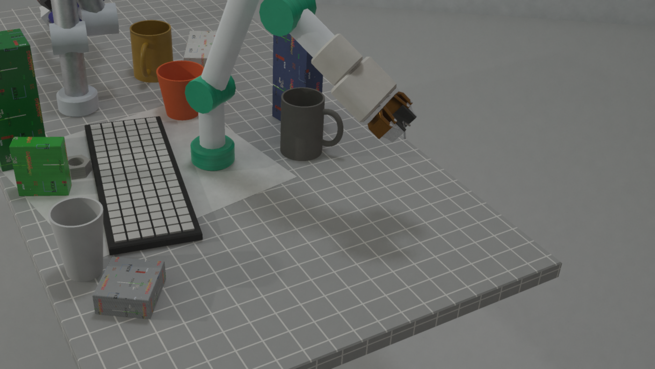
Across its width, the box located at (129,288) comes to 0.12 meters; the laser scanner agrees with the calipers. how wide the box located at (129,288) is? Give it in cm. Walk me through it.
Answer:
Real size ≈ 12.0 cm (as stated)
There's nothing to calculate: the width is 12.0 cm.
